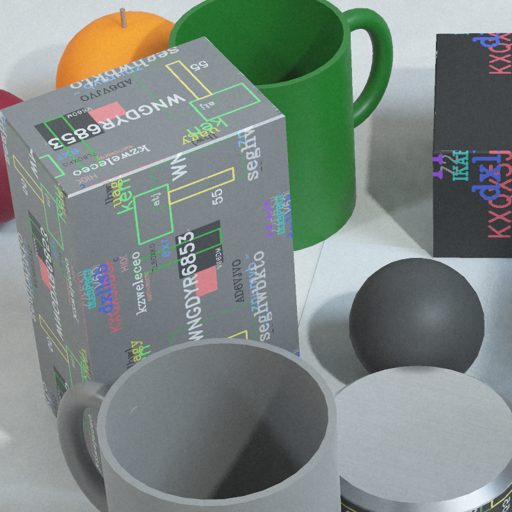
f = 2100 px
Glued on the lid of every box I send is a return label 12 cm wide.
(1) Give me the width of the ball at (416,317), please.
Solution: 5.5 cm
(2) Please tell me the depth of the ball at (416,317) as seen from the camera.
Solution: 85.9 cm
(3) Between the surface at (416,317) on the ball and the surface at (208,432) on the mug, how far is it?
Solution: 11 cm
